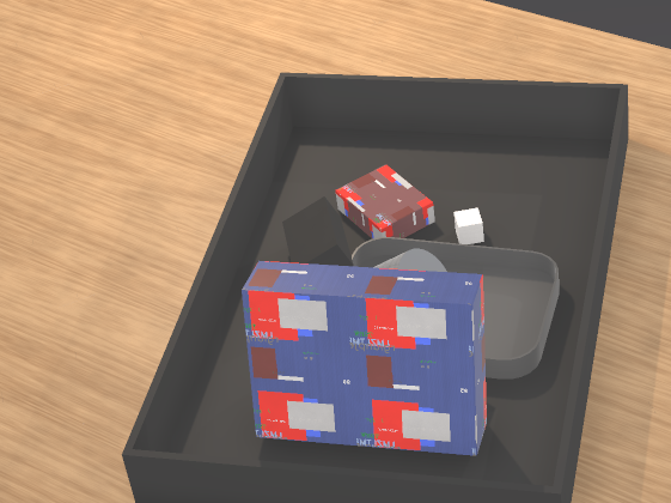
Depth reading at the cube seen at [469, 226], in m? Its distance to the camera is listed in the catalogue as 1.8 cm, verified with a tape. I think there's been a mix-up: it looks like 1.84 m, not 1.8 cm.
